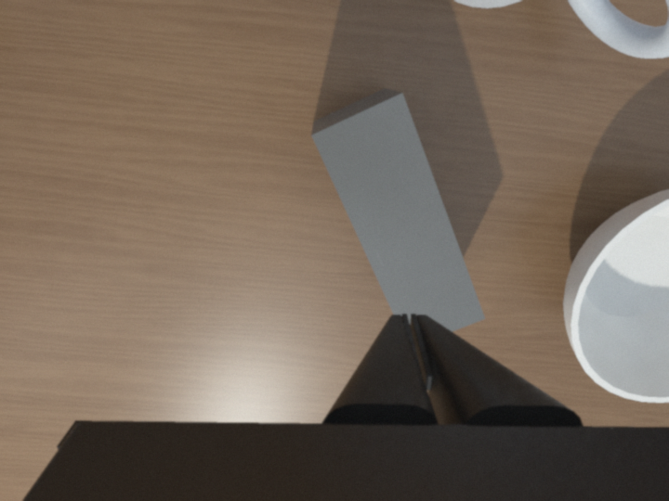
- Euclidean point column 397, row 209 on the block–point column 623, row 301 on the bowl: 150 mm.
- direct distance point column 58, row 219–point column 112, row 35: 89 mm.
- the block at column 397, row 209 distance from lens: 167 mm.
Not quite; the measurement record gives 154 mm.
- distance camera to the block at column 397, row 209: 154 mm.
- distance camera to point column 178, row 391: 231 mm.
